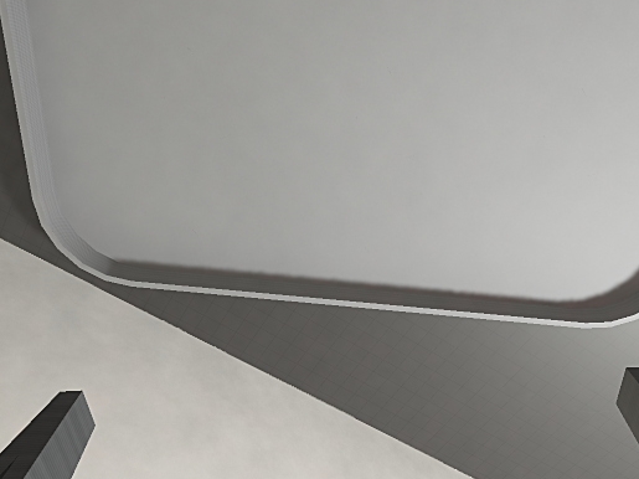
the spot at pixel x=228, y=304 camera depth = 289 mm
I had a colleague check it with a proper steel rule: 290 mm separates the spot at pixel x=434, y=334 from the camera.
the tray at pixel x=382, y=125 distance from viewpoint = 241 mm
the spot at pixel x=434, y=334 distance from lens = 290 mm
